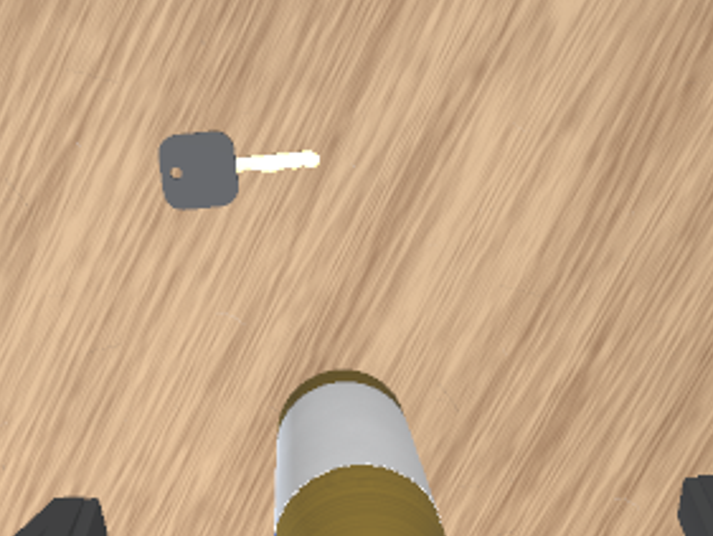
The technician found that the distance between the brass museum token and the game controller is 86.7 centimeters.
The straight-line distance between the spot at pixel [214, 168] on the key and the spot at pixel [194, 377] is 7.6 centimeters.
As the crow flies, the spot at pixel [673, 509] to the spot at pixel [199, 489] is 18.3 centimeters.
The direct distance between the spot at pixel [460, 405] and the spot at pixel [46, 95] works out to 18.2 centimeters.
